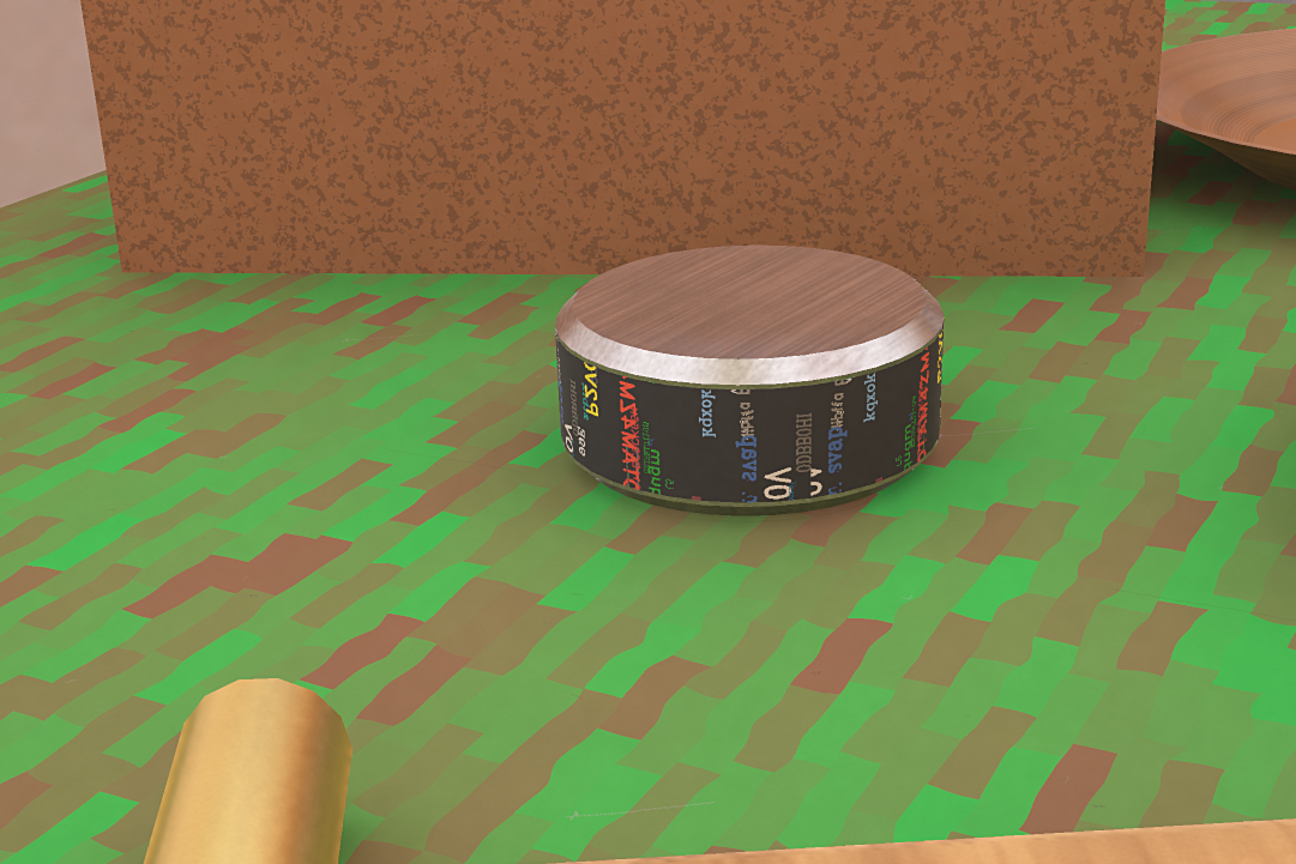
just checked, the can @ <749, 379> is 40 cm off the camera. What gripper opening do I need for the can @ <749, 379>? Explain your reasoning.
Distance = 40.0 cm (your figure)
Endpoints: (558, 381), (941, 381)
Span in the image = 941 - 558 = 383 px
Focal length ~ 1870 px
True span = distance * span in the image / focal length = 40.0 * 383 / 1870 = 8.2 cm
